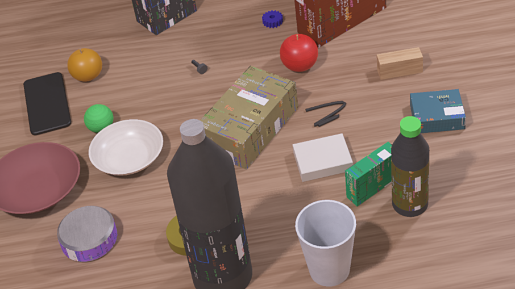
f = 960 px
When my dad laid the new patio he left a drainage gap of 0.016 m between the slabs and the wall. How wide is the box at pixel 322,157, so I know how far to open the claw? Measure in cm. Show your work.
Distance from the camera ≈ 155.2 cm
Edges: (297, 163), (348, 151)
Size in pixels = √((348 - 297)² + (163 - 151)²) = 52 px
Actual size = distance from the camera · size in pixels / focal length = 155.2 · 52 / 960 = 8.4 cm
